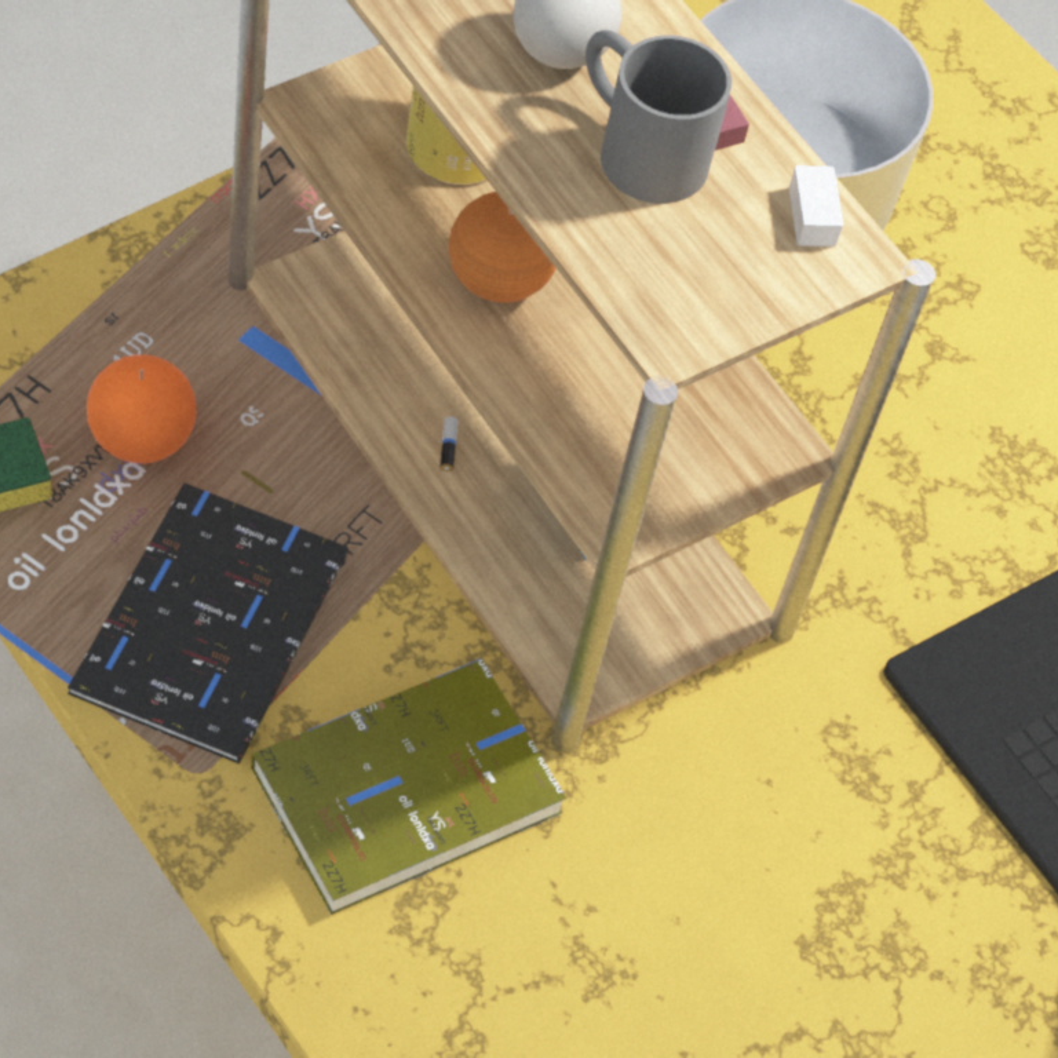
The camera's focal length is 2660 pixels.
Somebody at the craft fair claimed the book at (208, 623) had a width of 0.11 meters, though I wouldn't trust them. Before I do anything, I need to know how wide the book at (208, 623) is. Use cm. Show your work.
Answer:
Distance from the camera ≈ 188.8 cm
Endpoints: (129, 580), (290, 663)
Size in pixels = √((290 - 129)² + (663 - 580)²) = 181 px
Actual size = distance from the camera · size in pixels / focal length = 188.8 · 181 / 2660 = 12.8 cm
